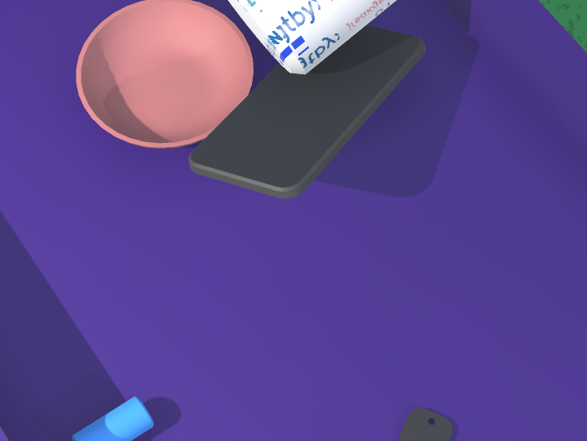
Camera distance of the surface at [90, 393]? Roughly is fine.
approximately 77 cm

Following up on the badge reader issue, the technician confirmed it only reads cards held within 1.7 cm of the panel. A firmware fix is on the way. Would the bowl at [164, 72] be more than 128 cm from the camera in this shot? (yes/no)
no

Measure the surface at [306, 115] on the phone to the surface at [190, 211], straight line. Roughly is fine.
approximately 9 cm

